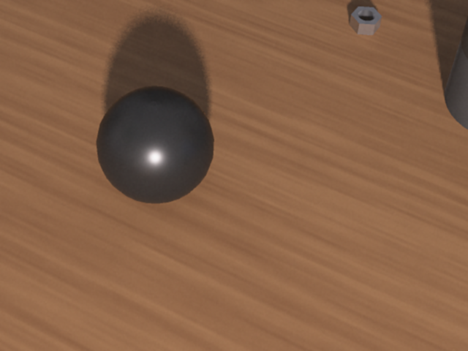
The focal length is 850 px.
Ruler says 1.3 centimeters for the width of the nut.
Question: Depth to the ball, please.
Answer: roughly 28 centimeters

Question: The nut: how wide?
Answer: 1.3 centimeters

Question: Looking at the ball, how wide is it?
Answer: roughly 4 centimeters

